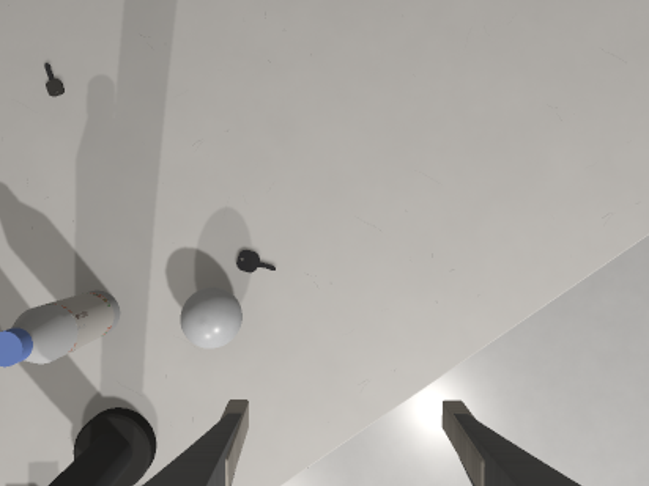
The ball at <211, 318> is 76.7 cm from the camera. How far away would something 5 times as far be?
383.5 cm.
